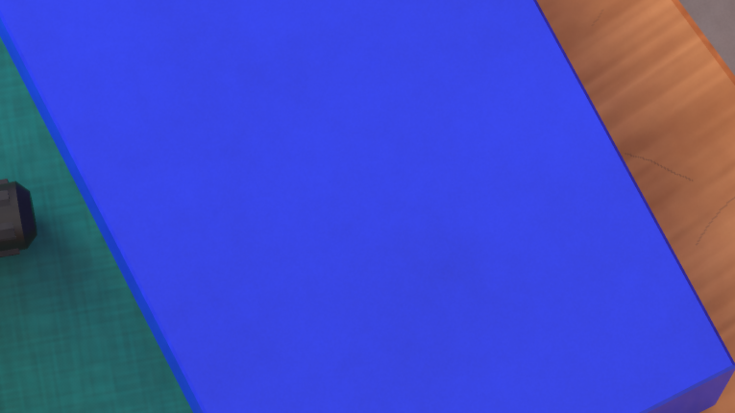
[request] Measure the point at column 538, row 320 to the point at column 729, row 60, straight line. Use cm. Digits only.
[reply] 90.3
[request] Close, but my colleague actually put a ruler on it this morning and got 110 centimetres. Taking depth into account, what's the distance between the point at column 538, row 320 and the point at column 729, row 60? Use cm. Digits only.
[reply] 110
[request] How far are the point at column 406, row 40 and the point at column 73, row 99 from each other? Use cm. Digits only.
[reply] 9.9
